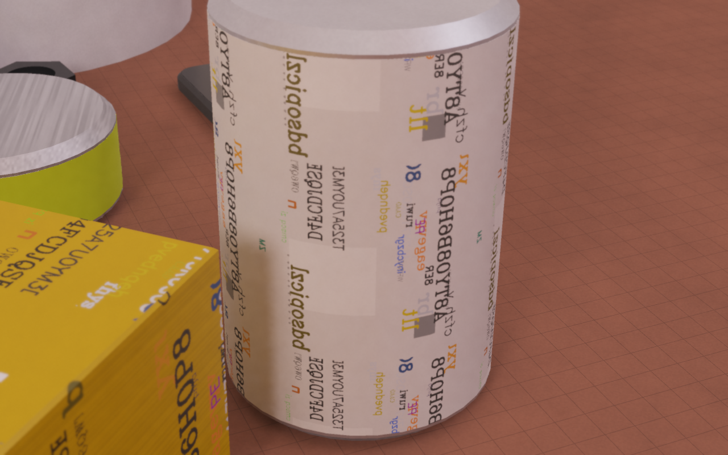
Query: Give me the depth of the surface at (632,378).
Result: roughly 12.4 inches
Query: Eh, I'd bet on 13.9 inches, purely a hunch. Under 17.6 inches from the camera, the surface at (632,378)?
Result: yes
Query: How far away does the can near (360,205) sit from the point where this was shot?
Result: roughly 9.9 inches
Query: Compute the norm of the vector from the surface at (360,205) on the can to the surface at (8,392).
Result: roughly 3.6 inches
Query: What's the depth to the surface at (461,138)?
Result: roughly 9.9 inches
